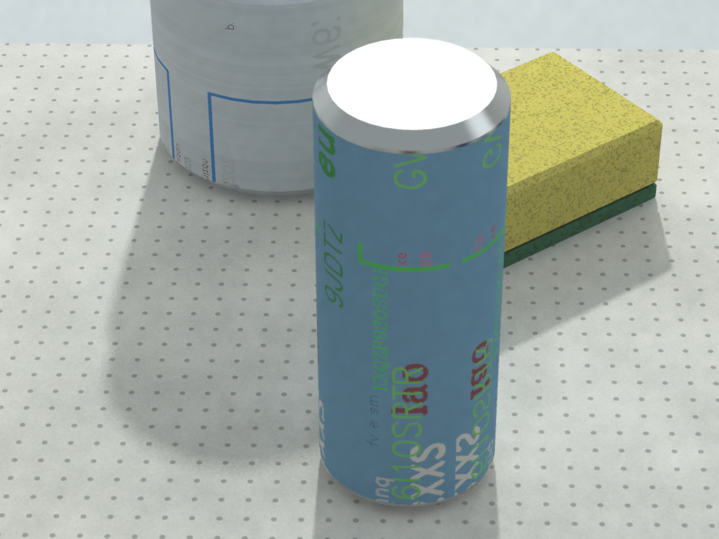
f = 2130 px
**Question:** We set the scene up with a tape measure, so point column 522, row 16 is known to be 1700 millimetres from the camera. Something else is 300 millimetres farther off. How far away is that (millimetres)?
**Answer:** 2000 millimetres

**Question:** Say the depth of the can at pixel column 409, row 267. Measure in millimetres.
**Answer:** 461 millimetres

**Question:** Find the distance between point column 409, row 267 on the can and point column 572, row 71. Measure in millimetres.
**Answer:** 171 millimetres

